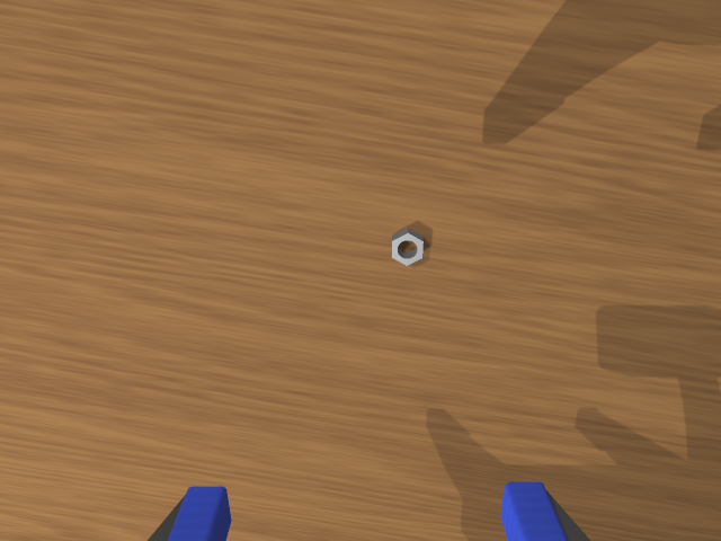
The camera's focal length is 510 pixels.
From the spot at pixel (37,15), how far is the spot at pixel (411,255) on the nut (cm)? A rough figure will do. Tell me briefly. Approximately 17 centimetres.
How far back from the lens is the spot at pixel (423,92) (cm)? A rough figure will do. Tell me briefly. About 19 centimetres from the camera.
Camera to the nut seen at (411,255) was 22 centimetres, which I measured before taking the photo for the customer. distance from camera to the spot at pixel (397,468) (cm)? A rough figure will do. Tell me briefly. 28 centimetres.
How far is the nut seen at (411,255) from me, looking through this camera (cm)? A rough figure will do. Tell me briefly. The stated value is 22 centimetres.
